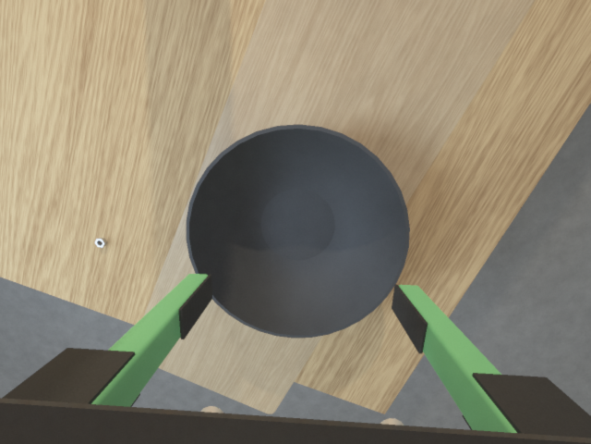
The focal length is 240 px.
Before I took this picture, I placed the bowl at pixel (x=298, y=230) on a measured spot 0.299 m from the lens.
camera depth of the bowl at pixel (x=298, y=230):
0.299 m
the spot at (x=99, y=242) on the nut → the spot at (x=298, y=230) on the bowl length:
0.258 m
